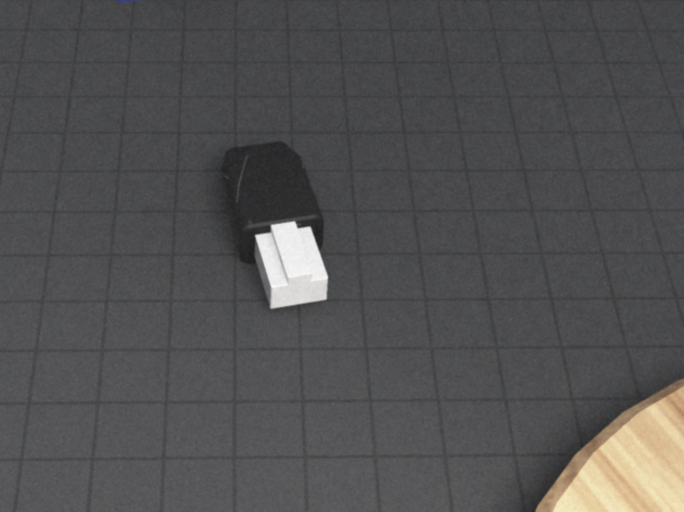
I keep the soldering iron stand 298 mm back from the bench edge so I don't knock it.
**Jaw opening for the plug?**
about 19 mm

